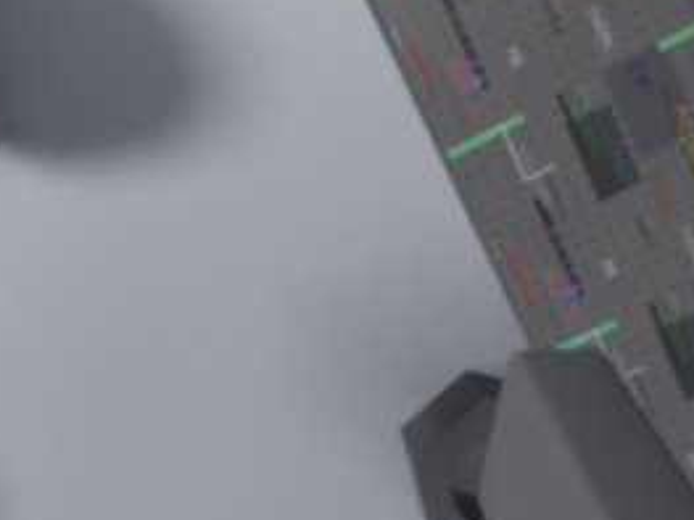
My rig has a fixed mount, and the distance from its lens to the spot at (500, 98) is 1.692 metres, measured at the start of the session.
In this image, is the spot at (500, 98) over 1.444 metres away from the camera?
Yes.
